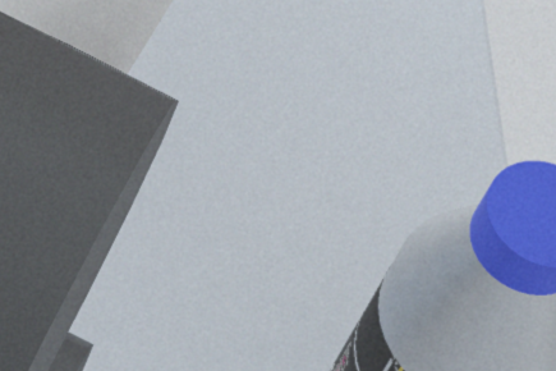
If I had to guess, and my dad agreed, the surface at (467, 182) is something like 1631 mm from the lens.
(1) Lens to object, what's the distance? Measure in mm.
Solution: 980 mm.
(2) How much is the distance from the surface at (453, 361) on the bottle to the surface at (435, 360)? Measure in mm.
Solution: 5 mm.
